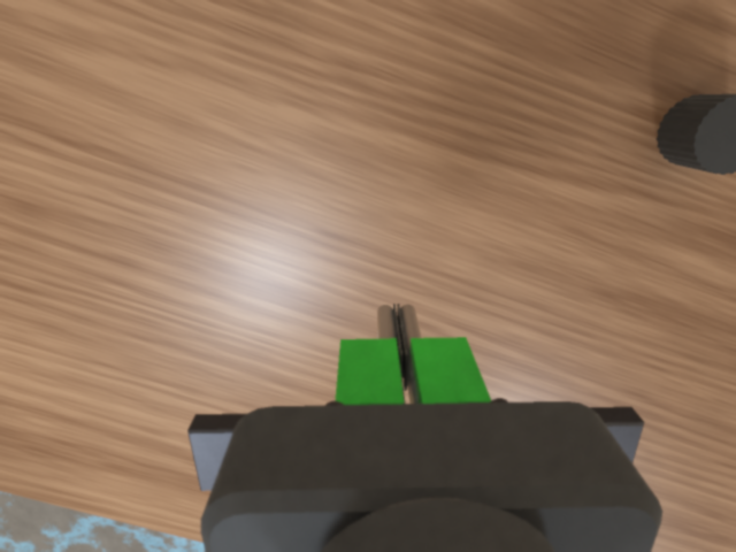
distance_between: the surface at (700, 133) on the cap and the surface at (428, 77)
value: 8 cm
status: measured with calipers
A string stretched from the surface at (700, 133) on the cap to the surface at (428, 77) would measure 8 cm.
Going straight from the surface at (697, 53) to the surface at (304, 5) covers 12 cm.
